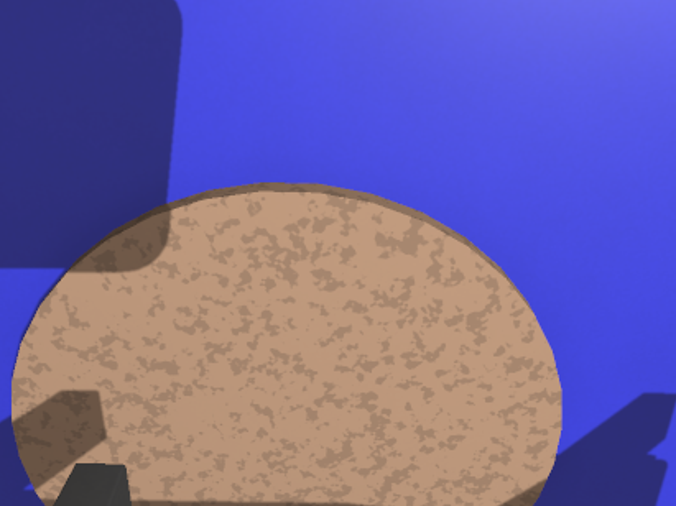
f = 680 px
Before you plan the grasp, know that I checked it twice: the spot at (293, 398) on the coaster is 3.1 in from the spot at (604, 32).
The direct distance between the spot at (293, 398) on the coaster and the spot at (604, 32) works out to 3.1 in.
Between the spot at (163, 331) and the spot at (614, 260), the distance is 3 in.
